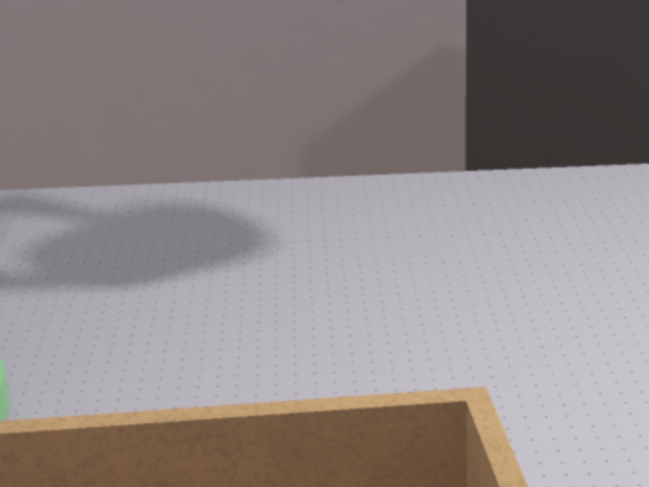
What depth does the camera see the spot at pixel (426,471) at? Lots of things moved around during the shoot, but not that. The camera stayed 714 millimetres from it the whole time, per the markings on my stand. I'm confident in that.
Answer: 714 millimetres.
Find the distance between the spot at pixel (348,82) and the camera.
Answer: Approximately 3575 millimetres.
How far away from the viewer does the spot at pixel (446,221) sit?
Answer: Approximately 1373 millimetres.
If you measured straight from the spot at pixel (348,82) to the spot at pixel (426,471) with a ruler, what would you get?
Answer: Approximately 2910 millimetres.
